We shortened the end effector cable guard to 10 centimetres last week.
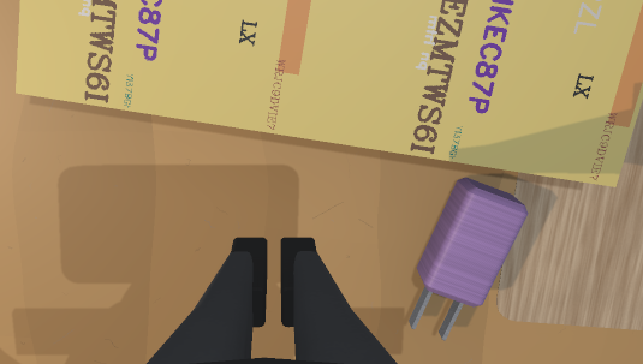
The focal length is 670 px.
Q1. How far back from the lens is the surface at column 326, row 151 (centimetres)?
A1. 25.4 centimetres

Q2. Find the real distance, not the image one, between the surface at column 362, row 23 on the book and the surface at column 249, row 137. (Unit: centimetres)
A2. 6.2 centimetres

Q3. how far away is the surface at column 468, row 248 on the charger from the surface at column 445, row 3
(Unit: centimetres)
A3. 8.6 centimetres

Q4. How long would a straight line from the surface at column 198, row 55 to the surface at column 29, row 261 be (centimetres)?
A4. 11.3 centimetres

